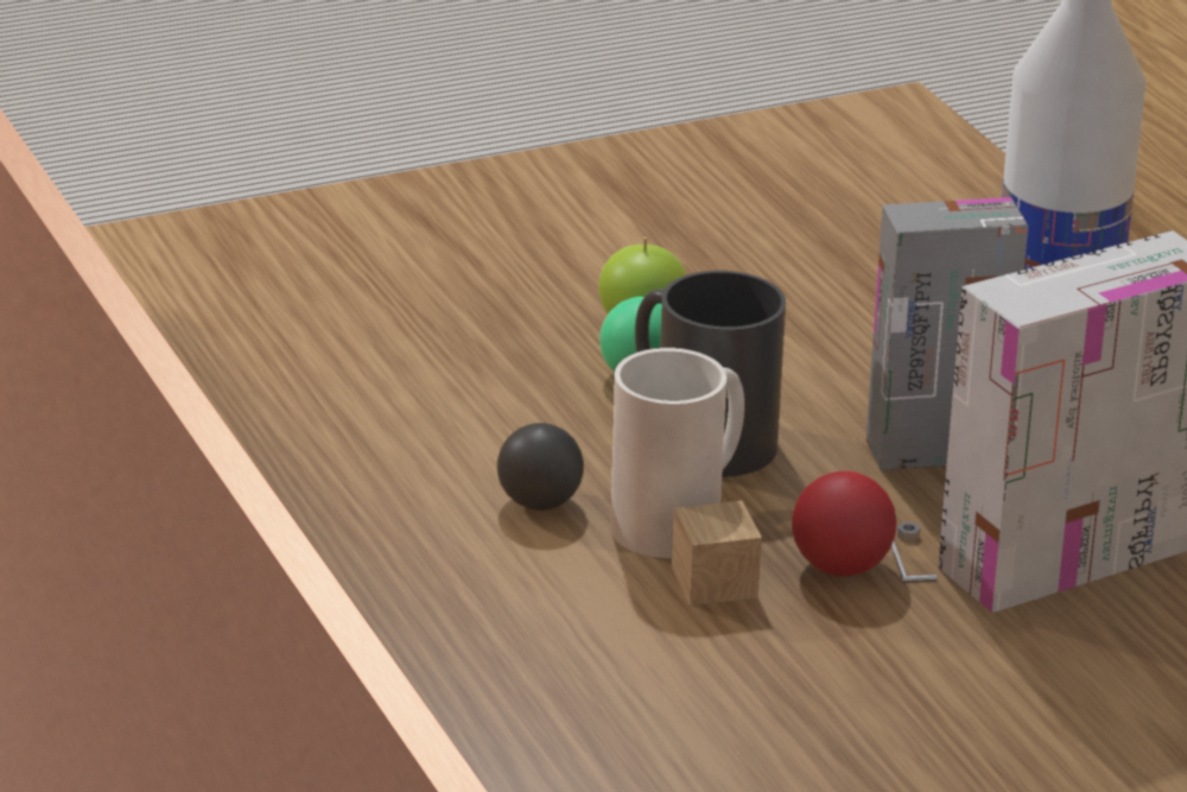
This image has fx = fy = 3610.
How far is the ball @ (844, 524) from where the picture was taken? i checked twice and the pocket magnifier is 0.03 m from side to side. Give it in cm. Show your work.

Physical size ≈ 6.6 cm
Edge pixels: (792, 523), (896, 523)
Size in pixels = 896 - 792 = 104 px
Depth = focal length · physical size / size in pixels = 3610 · 6.6 / 104 = 229.1 cm
